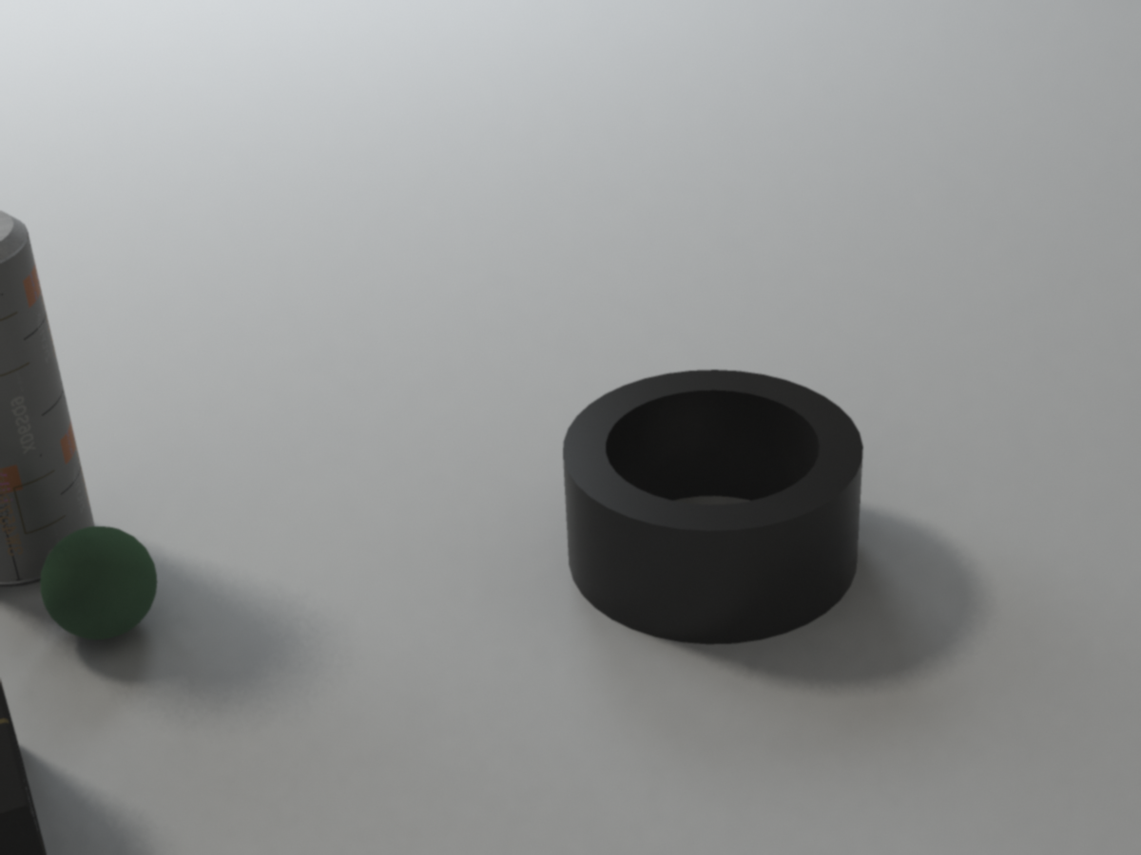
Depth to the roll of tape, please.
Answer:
23 inches
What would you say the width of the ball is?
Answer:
1.5 inches
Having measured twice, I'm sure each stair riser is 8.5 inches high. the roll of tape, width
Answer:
4 inches
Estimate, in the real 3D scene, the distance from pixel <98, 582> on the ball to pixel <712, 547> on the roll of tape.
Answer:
8.2 inches
